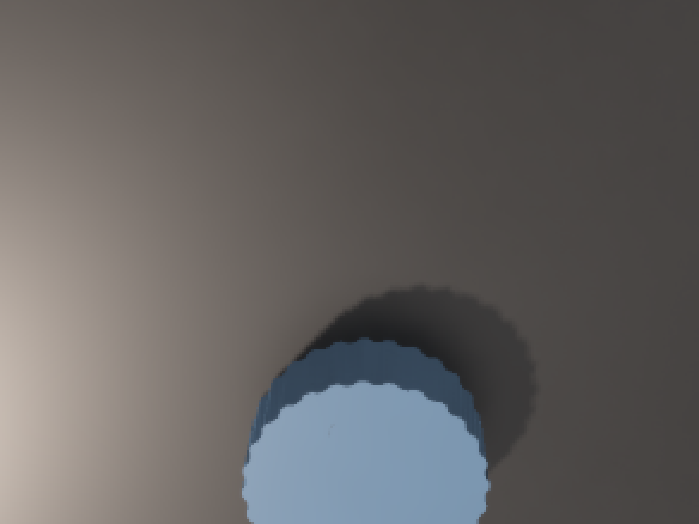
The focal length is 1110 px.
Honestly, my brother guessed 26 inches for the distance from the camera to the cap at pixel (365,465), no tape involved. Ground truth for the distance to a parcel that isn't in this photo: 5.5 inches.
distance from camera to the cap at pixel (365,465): 7.2 inches
